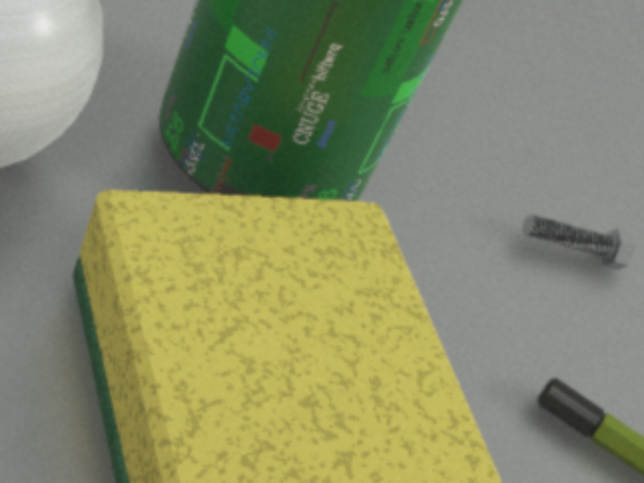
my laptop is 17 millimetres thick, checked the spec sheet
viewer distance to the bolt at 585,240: 298 millimetres
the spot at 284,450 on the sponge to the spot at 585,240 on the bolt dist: 133 millimetres
